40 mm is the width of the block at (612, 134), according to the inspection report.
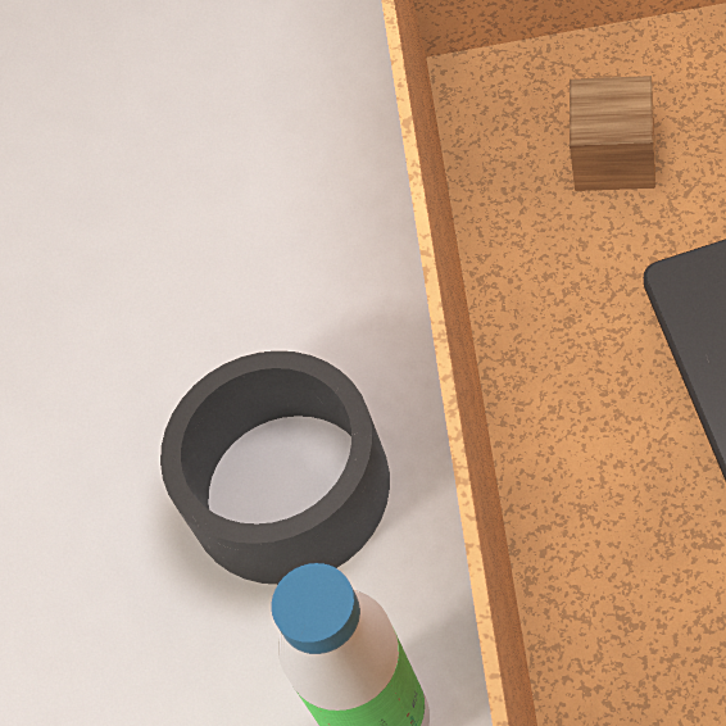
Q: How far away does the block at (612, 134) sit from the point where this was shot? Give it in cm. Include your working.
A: True size = 4.0 cm (from the question)
Edges: (569, 134), (652, 132)
Size in the image = √((652 − 569)² + (134 − 132)²) = 83 px
Focal length ≈ 1720 px
Distance from the camera = focal length × true size ÷ size in the image = 1720 × 4.0 ÷ 83 = 82.9 cm
